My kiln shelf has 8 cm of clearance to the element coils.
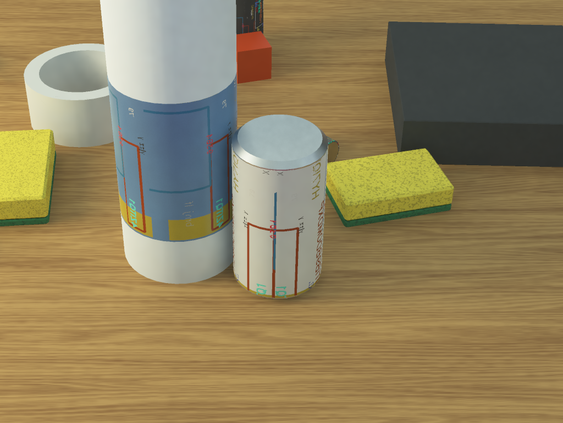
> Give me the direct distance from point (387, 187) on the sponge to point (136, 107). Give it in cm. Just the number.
23.8
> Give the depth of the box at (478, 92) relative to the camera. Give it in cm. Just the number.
89.2
